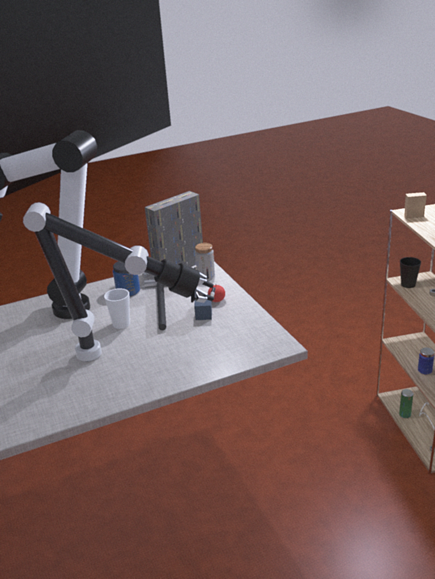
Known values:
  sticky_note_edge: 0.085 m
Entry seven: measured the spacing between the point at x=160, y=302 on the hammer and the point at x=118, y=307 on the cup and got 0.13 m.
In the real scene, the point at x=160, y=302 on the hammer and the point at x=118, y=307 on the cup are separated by 0.13 m, point to point.
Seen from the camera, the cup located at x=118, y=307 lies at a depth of 1.47 m.
